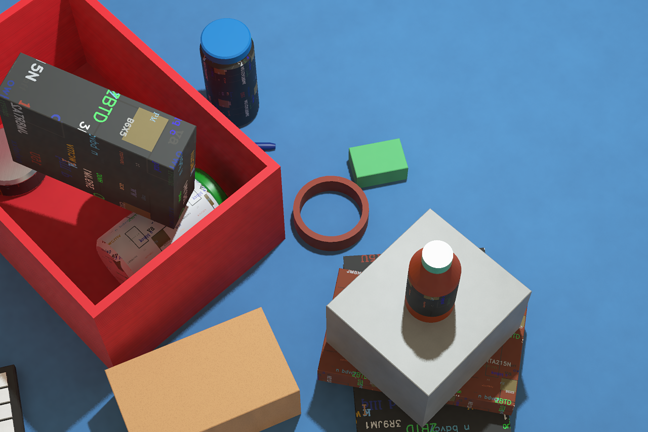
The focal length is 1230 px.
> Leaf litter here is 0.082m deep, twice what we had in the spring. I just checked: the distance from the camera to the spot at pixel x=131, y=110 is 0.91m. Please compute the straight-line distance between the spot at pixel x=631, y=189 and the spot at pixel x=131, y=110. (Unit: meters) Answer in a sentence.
The vector from the spot at pixel x=631, y=189 to the spot at pixel x=131, y=110 has a length of 0.47m.
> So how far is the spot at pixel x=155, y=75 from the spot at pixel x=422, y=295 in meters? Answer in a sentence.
A straight line from the spot at pixel x=155, y=75 to the spot at pixel x=422, y=295 would be 0.32m long.
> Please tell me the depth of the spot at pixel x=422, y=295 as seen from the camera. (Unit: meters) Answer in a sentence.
The spot at pixel x=422, y=295 has a depth from the camera of 0.89m.
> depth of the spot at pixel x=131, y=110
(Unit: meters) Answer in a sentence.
The range from the camera to the spot at pixel x=131, y=110 is 0.91m.
